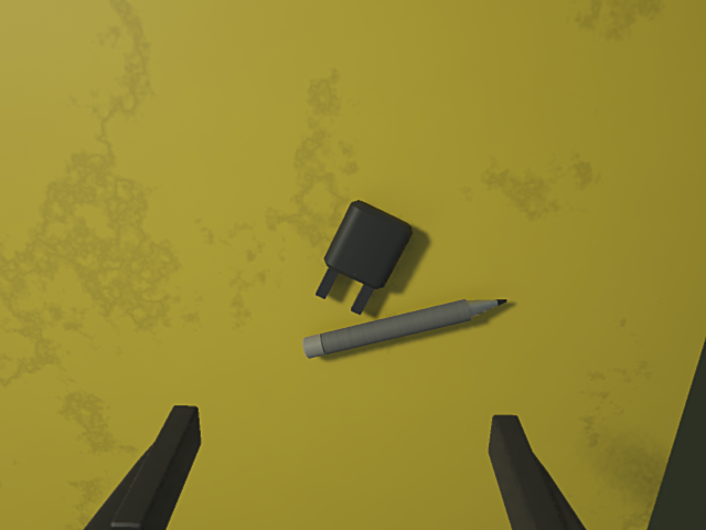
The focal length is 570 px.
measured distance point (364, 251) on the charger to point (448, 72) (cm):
10
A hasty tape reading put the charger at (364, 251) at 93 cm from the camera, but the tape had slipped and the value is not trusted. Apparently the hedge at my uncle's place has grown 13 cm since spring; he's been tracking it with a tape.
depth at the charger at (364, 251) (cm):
31
